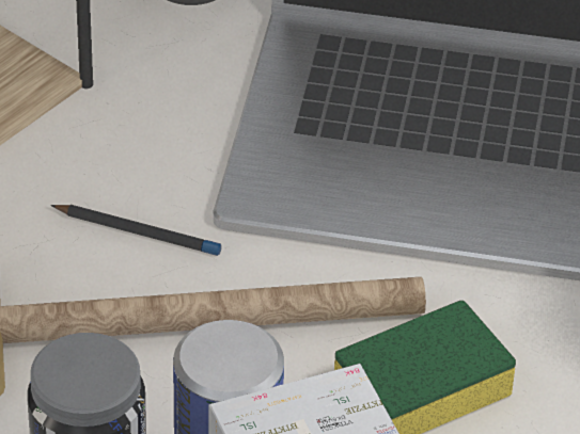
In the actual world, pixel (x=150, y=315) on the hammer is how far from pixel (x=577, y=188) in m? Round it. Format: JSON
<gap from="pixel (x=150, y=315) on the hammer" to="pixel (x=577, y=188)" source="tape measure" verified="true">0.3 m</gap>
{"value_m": 0.3}
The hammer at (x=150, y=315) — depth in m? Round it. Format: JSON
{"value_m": 1.6}
